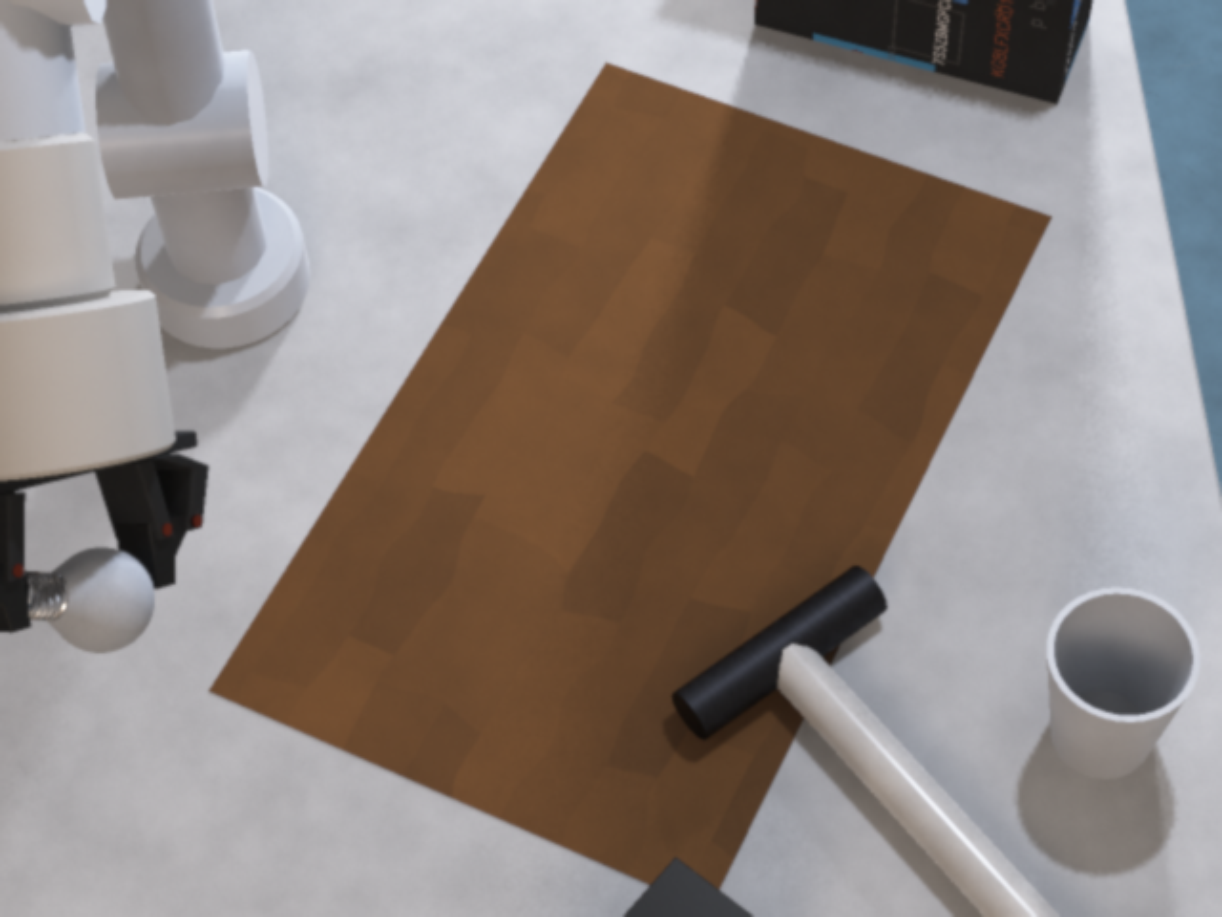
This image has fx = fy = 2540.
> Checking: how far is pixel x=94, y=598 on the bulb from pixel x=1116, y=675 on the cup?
51.7 cm
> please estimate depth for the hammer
116.7 cm
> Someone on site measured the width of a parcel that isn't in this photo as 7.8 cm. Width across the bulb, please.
3.8 cm
